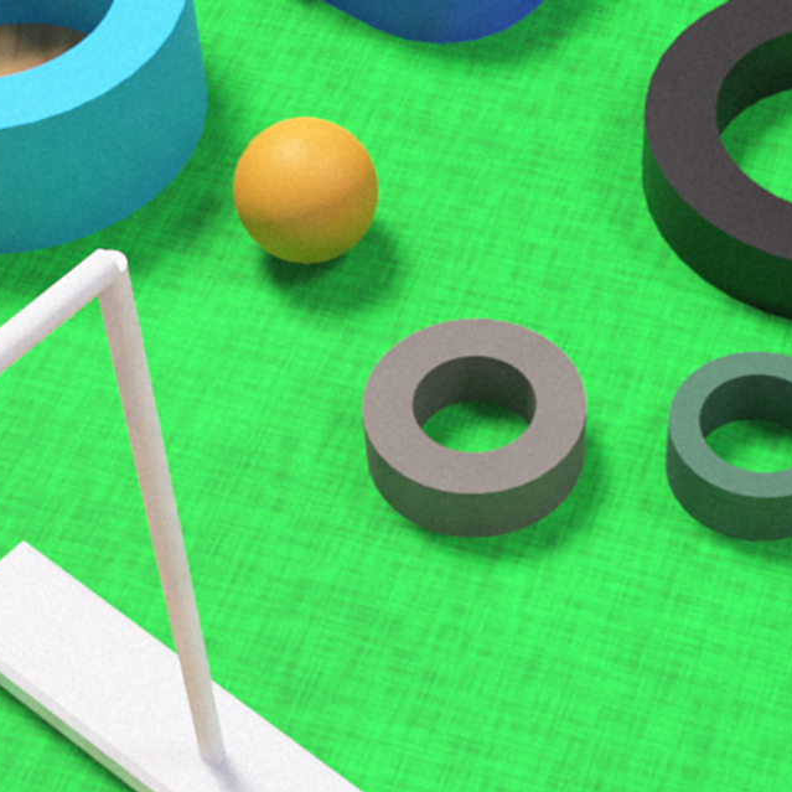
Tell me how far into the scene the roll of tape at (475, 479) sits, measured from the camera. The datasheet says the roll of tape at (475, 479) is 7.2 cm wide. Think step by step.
Physical span ~ 7.2 cm (given)
Opposite edges: (363, 428), (585, 428)
Span in the image = 585 - 363 = 222 px
Focal length ~ 2340 px
Depth = focal length * physical span / span in the image = 2340 * 7.2 / 222 = 75.9 cm
